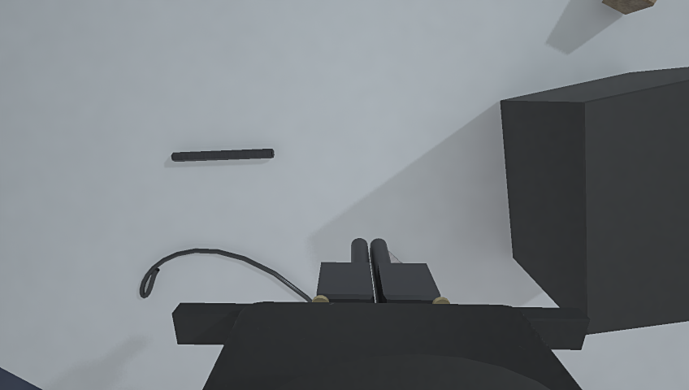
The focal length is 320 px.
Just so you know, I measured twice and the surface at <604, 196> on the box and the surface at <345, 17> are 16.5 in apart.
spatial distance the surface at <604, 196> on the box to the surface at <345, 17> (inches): 16.5
